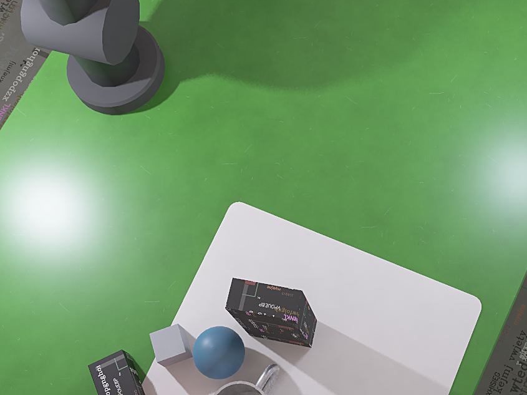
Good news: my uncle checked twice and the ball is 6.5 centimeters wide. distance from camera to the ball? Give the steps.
True size ≈ 6.5 cm (given)
Endpoints: (193, 352), (244, 352)
Size in pixels = 244 - 193 = 51 px
Focal length ≈ 930 px
Distance = focal length * true size / size in pixels = 930 * 6.5 / 51 = 118.5 cm
